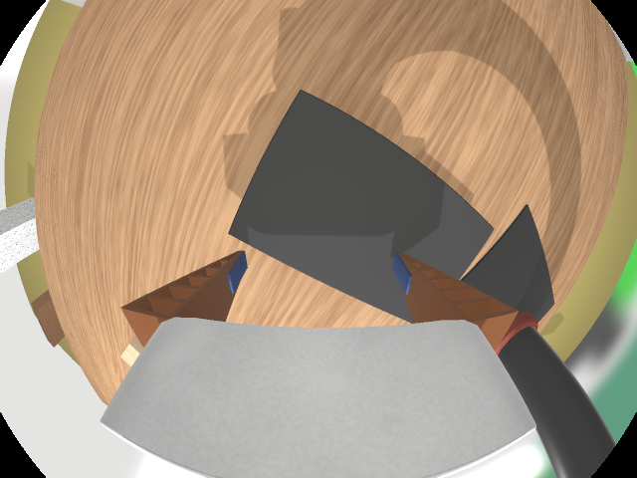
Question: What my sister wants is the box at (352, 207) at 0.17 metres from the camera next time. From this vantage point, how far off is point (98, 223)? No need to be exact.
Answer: about 0.17 metres

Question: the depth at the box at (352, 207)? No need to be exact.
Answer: about 0.12 metres

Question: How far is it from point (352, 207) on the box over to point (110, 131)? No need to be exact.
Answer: about 0.24 metres

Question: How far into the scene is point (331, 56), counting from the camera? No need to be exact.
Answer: about 0.12 metres

